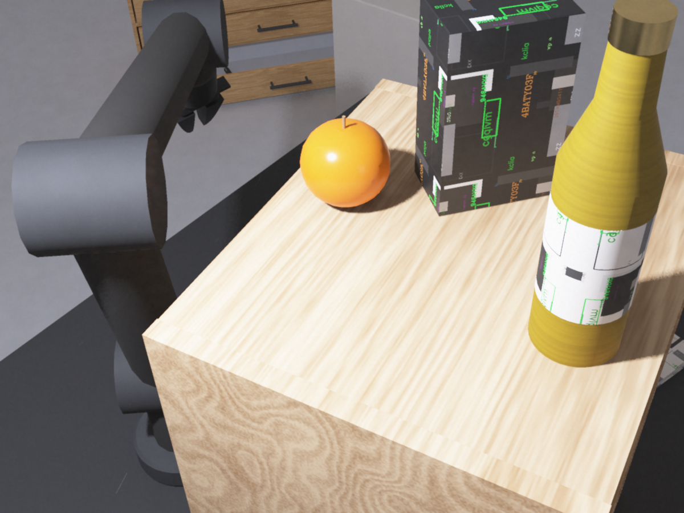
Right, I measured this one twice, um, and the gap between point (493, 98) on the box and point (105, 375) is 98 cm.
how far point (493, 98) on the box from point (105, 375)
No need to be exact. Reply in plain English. It's 98 cm, as stated.
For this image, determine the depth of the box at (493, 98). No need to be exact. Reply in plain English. 77 cm.
